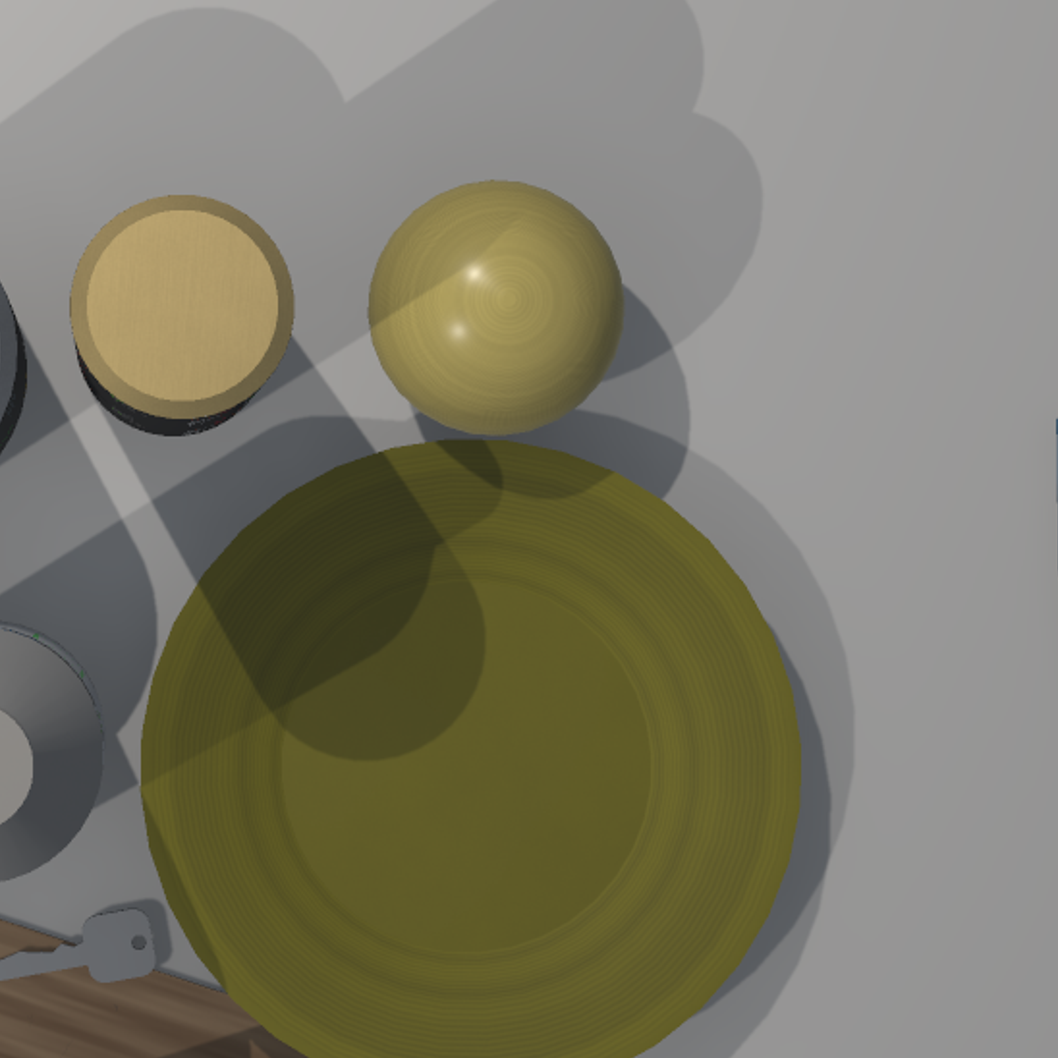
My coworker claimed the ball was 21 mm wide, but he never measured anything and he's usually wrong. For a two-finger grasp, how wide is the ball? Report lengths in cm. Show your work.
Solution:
Depth ~ 96.7 cm
Edges: (406, 398), (586, 218)
Size in pixels = sqrt((586 - 406)**2 + (398 - 218)**2) = 255 px
Focal length ~ 3760 px
Real size = depth * size in pixels / focal length = 96.7 * 255 / 3760 = 6.6 cm
